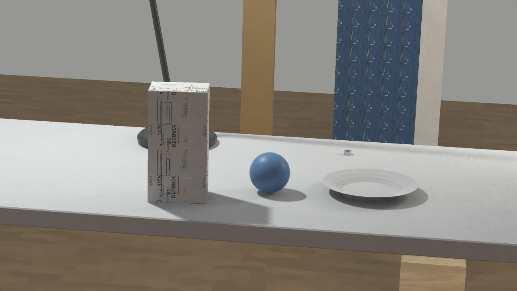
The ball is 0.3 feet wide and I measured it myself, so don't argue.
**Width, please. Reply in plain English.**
It's 0.3 feet, as stated.

